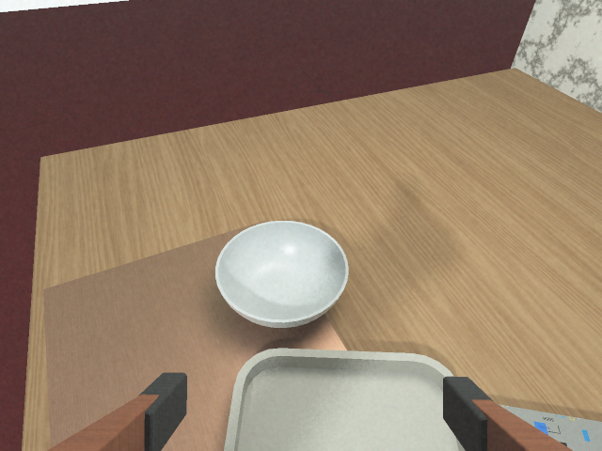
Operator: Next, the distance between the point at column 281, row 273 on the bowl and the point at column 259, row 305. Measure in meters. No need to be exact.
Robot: 0.05 meters
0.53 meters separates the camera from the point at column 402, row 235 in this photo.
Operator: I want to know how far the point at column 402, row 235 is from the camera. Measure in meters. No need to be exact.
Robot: 0.53 meters
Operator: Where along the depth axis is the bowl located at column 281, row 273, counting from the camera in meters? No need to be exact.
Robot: 0.47 meters
